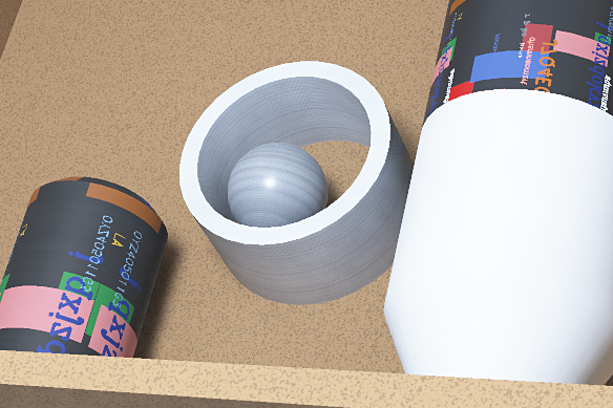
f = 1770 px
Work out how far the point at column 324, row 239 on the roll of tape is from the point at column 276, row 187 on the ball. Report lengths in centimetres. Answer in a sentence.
The 3D distance between the point at column 324, row 239 on the roll of tape and the point at column 276, row 187 on the ball comes to 3.8 centimeters.
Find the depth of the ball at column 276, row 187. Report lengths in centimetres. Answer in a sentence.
Seen from the camera, the ball at column 276, row 187 lies at a depth of 73.4 centimeters.
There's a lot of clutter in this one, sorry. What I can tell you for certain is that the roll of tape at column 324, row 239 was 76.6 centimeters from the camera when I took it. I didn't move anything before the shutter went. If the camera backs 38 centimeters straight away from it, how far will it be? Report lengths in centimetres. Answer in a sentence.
It works out to 114.6 centimeters.
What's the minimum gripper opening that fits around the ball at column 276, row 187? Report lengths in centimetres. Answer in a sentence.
Edge to edge, the ball at column 276, row 187 spans 4.5 centimeters.
